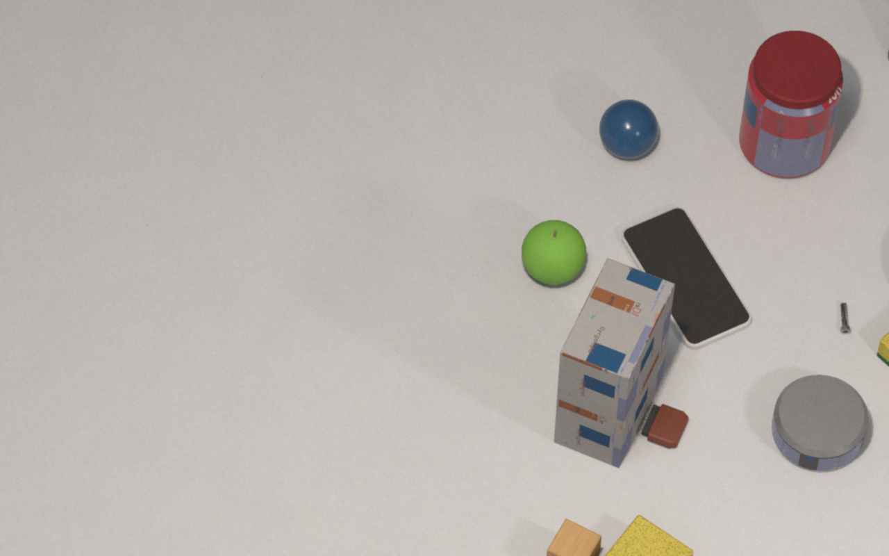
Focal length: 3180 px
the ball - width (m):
0.06
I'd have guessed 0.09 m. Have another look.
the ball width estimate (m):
0.06
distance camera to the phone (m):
2.98
